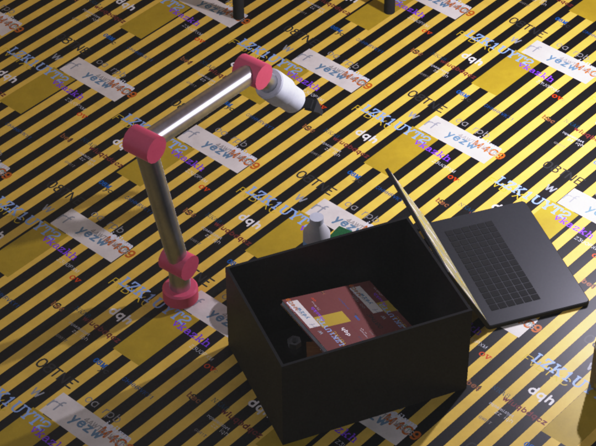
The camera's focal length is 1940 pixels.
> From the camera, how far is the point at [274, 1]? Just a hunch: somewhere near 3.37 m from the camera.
4.94 m
